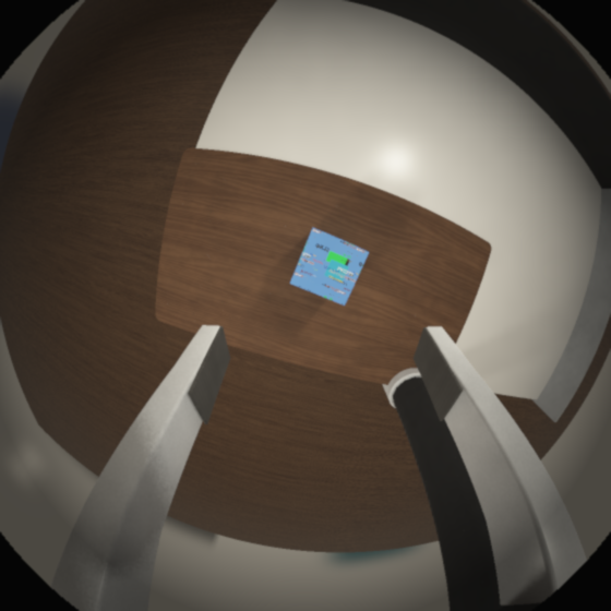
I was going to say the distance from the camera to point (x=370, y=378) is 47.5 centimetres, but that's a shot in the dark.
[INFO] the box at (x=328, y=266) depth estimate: 25.6 centimetres
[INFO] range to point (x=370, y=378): 40.8 centimetres
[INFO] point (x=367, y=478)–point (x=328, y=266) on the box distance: 212.3 centimetres
